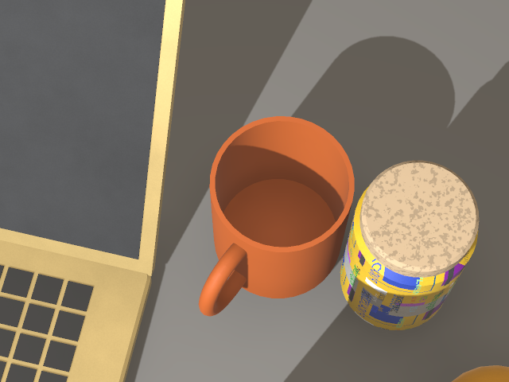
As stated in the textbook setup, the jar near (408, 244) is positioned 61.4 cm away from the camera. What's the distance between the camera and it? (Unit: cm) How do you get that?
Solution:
Depth ≈ 61.4 cm (your figure)
So the depth is 61.4 cm.
